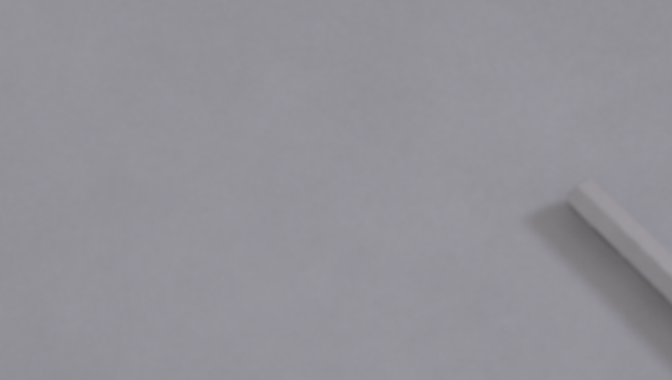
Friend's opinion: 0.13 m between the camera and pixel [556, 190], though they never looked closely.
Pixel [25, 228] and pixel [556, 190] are 0.064 m apart.
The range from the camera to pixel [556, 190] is 0.156 m.
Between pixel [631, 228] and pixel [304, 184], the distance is 0.038 m.
